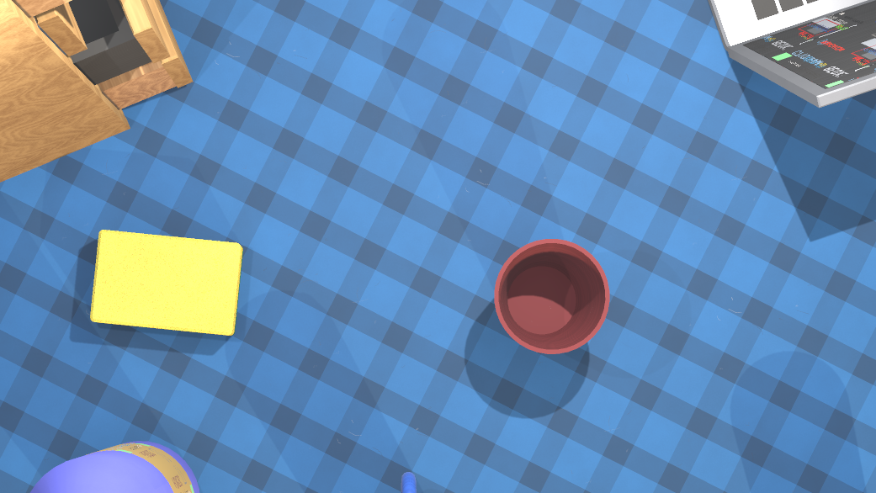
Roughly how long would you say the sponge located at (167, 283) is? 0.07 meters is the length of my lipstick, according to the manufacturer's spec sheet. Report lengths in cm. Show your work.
Depth ≈ 134.0 cm
Endpoints: (94, 275), (238, 289)
Apparent span = √((238 − 94)² + (289 − 275)²) = 145 px
Focal length ≈ 1880 px
Real span = depth × apparent span / focal length = 134.0 × 145 / 1880 = 10.3 cm
